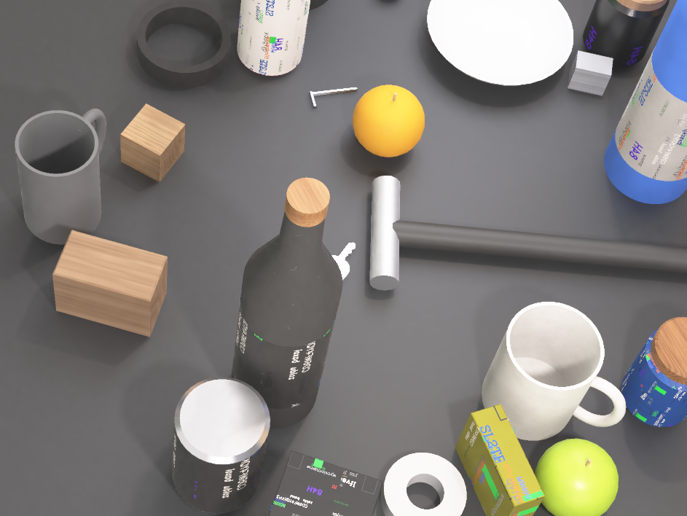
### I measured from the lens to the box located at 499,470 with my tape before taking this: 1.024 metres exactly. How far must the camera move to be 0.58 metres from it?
0.444 metres.

